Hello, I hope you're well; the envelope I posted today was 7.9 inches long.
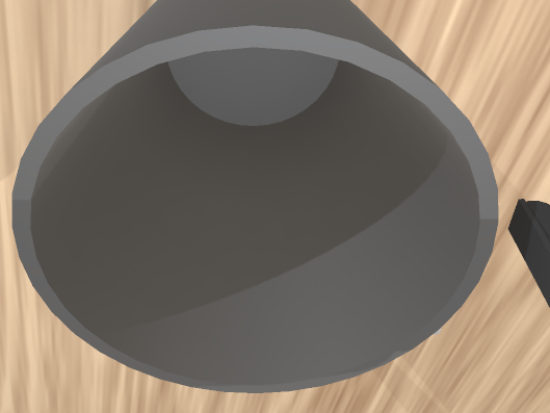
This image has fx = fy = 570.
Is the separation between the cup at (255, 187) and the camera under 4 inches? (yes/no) no
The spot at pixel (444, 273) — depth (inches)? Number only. 4.3
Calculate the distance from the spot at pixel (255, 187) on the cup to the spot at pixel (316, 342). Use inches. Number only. 2.1
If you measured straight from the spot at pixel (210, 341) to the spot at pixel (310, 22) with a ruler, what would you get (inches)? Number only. 3
